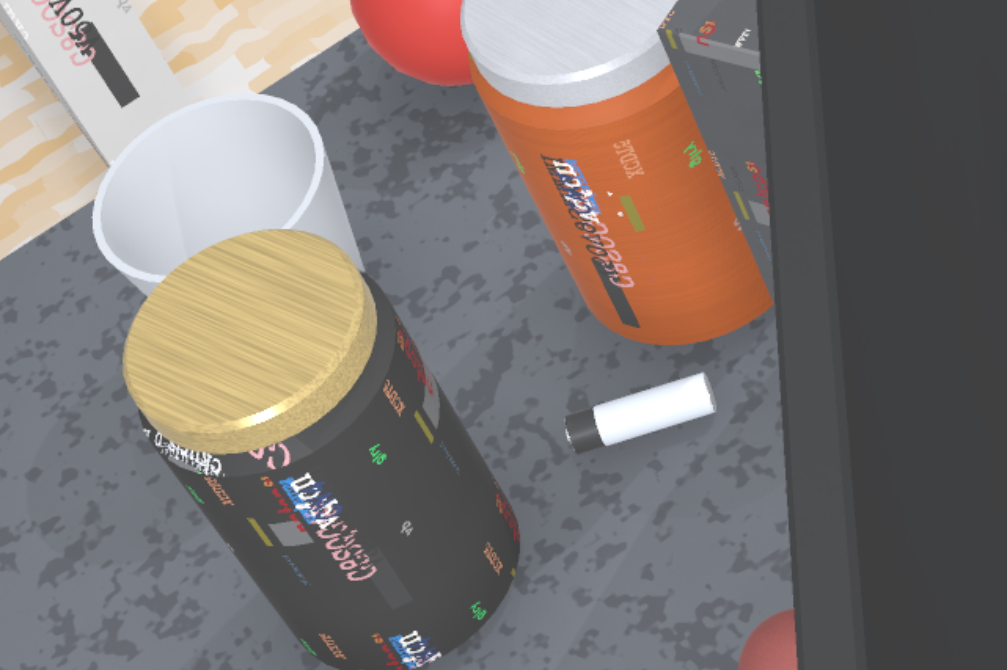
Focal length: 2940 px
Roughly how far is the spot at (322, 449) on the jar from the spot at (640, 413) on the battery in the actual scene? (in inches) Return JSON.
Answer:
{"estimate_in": 5.9}
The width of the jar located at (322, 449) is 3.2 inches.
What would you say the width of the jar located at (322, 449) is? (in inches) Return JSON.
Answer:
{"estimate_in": 3.2}
